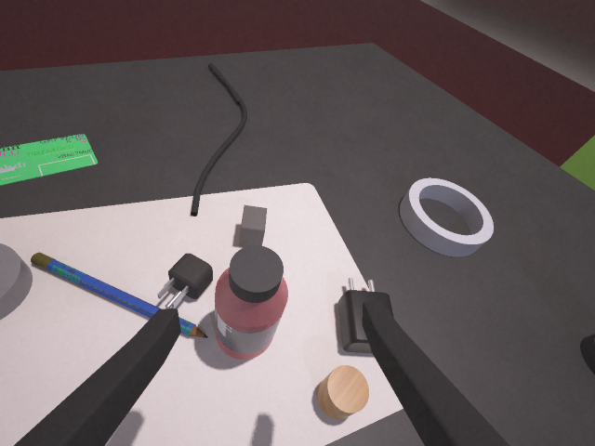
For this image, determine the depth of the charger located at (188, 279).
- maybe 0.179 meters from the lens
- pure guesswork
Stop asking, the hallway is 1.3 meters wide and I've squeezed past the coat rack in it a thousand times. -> 0.229 meters.
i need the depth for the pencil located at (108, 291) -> 0.23 meters.
